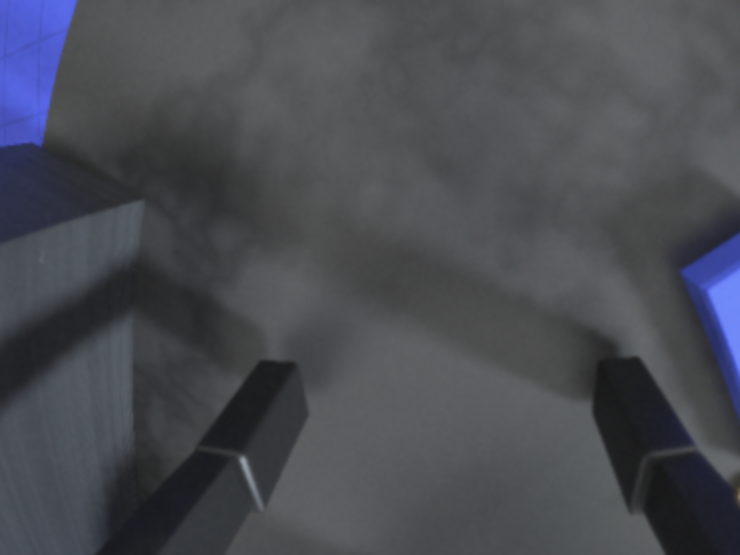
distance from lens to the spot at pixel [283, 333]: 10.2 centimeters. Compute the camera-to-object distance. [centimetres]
10.2 cm

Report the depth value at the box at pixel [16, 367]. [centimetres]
around 7.3 cm

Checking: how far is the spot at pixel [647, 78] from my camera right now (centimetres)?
around 6.7 cm

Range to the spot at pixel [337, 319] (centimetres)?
around 9.7 cm

